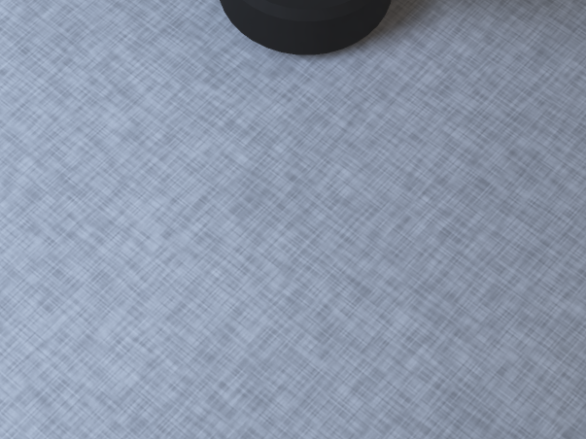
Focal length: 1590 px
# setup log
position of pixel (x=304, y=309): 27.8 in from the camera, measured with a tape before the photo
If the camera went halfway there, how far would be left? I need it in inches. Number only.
13.9
